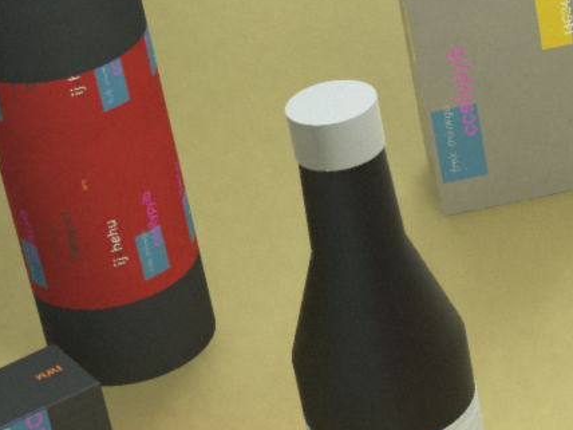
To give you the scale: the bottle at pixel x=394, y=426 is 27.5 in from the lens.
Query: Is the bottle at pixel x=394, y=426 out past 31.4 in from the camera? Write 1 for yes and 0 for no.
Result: 0
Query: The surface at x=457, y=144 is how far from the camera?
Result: 37.6 in.
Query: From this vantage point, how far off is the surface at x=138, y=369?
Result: 35.8 in.
